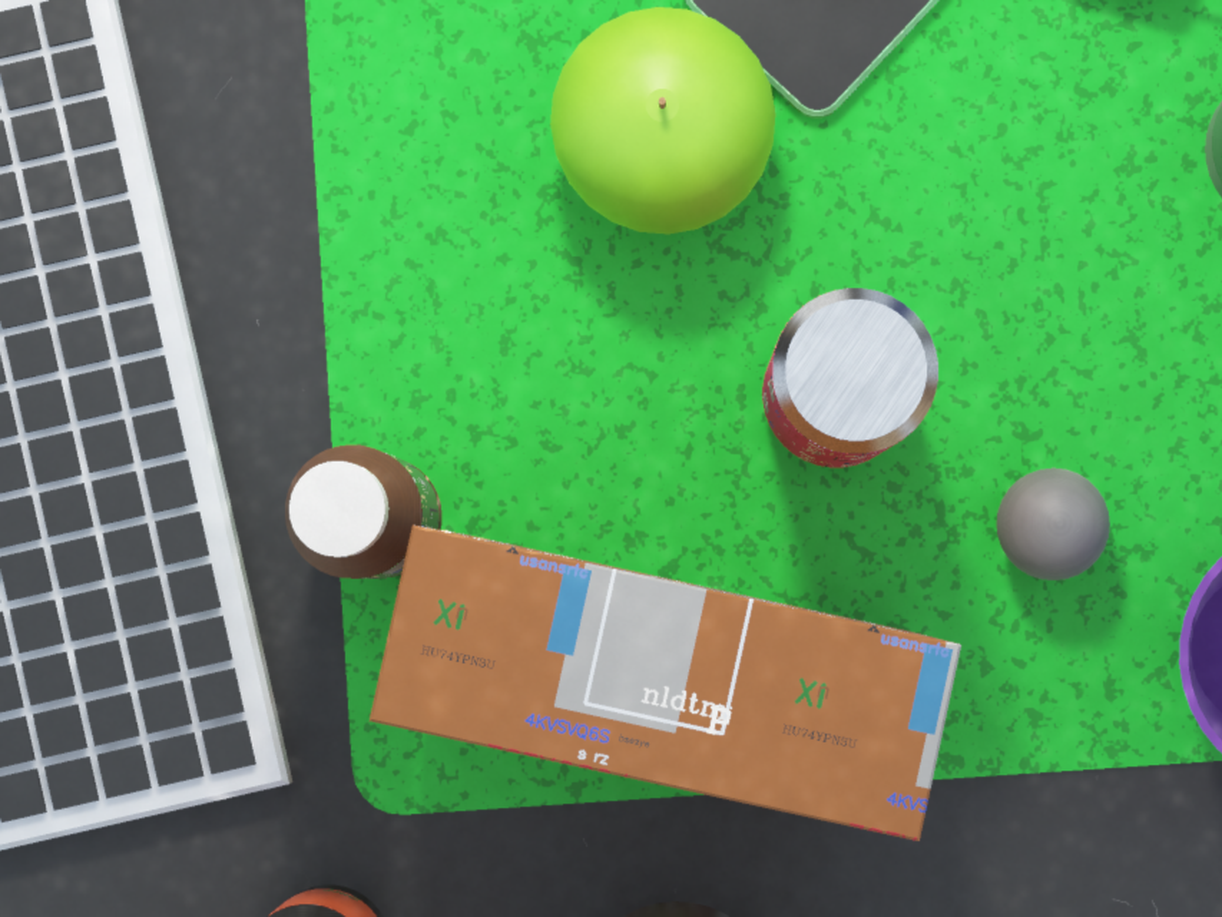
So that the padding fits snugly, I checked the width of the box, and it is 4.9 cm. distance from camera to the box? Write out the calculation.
True size = 4.9 cm (as stated)
Edge pixels: (644, 779), (687, 583)
Size in the image = √((687 - 644)² + (779 - 583)²) = 201 px
Focal length ≈ 3080 px
Distance = focal length · true size / size in the image = 3080 · 4.9 / 201 = 75.1 cm
